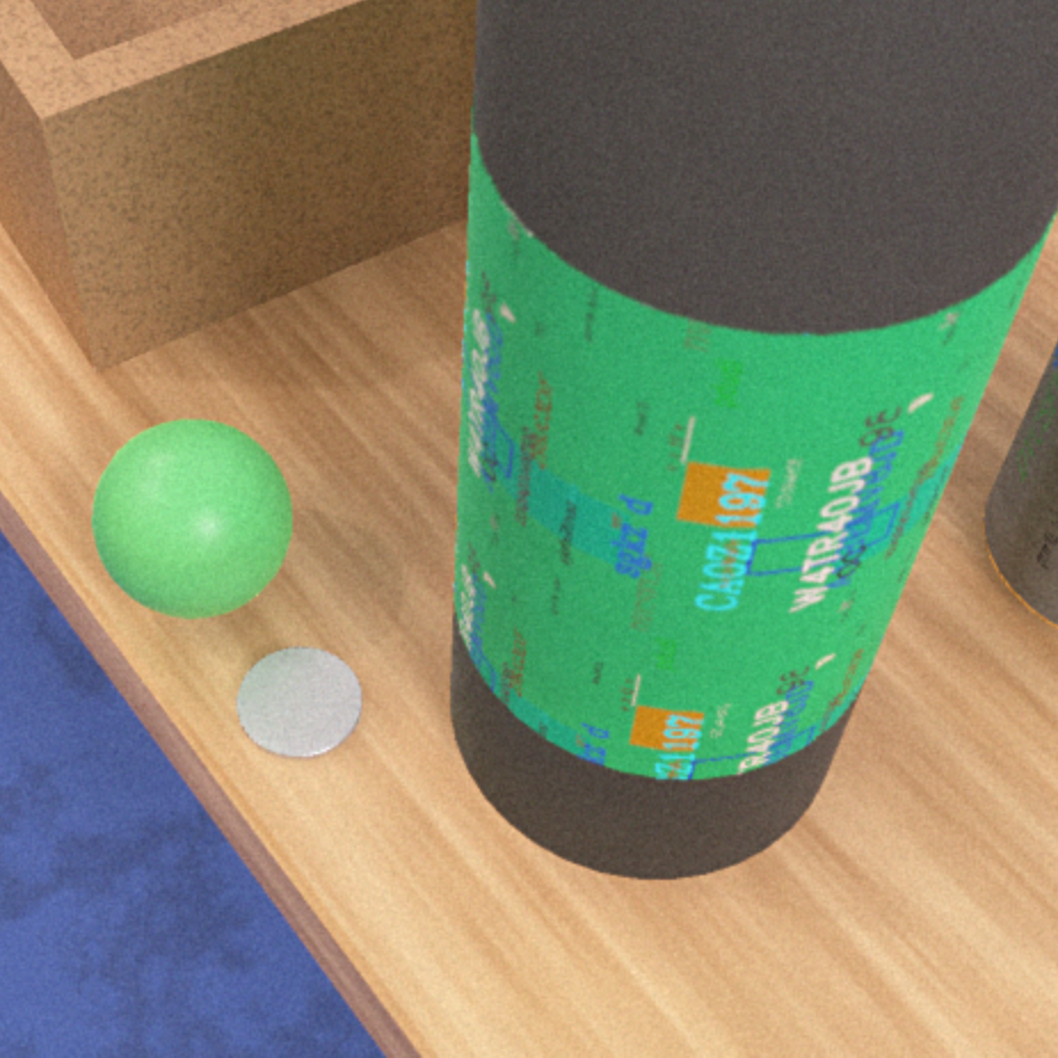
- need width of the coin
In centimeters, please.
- 2.5 cm
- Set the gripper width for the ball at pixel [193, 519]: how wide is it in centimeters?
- Maybe 3.8 cm.
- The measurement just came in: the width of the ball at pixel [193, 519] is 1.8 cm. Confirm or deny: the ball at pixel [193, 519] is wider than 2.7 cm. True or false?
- false
